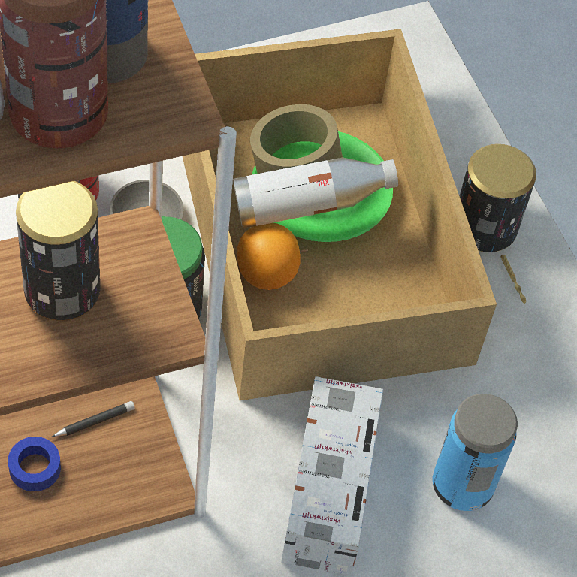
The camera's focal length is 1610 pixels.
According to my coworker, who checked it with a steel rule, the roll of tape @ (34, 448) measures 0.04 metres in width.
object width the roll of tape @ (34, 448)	0.04 metres
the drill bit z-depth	1.38 metres
